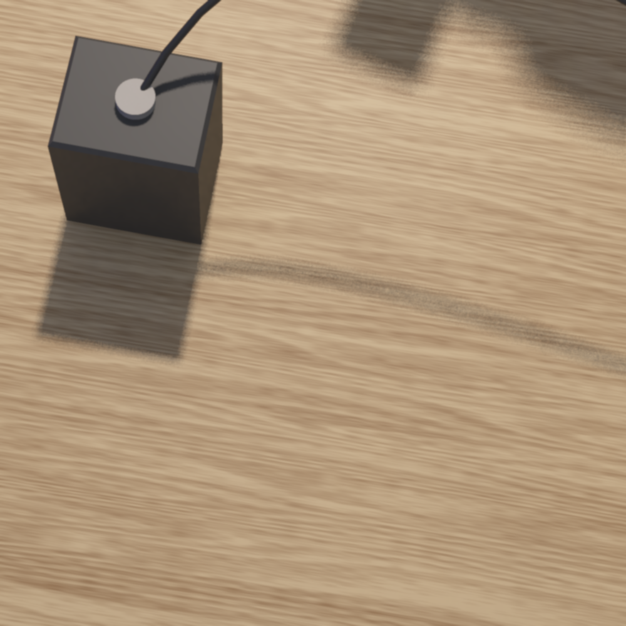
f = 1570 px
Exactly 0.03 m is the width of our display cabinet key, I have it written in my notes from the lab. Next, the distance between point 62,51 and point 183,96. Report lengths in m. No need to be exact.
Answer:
0.13 m.
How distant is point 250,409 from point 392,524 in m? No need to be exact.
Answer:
0.09 m.
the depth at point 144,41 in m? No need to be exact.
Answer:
0.79 m.
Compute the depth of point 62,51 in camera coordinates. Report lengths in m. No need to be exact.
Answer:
0.79 m.
